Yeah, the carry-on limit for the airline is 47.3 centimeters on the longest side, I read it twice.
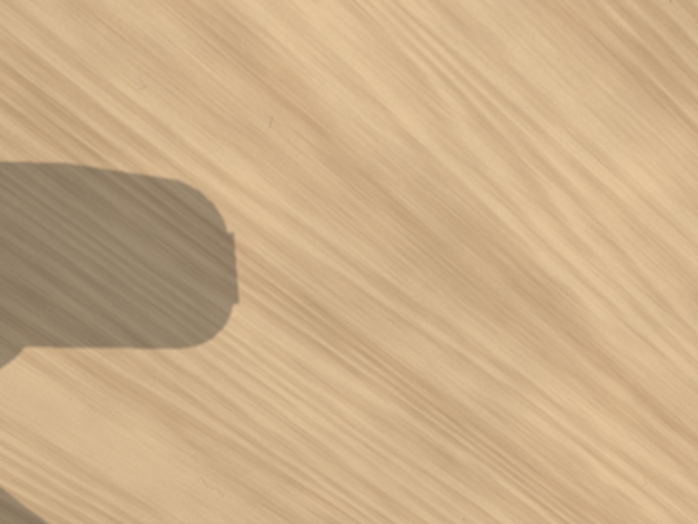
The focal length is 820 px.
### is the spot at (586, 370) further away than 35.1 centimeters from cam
no

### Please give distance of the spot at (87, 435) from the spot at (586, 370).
Roughly 15.1 centimeters in a straight line.

